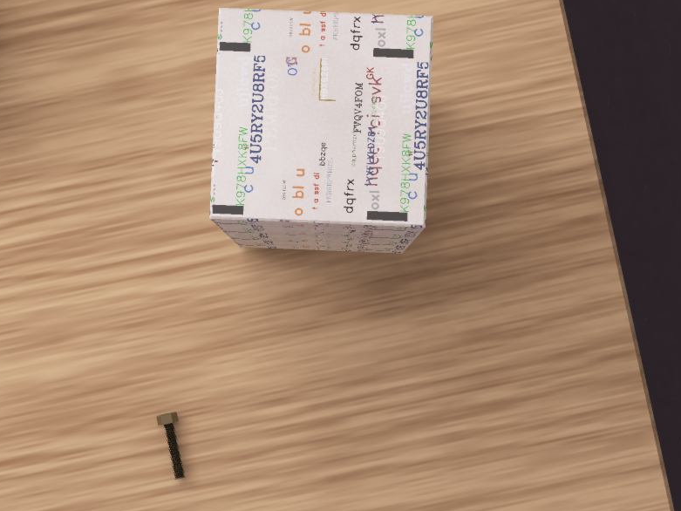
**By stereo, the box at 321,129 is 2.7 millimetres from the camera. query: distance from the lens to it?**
I think there's been a mix-up: it looks like 608 millimetres, not 2.7 millimetres.

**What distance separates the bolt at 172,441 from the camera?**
Around 804 millimetres

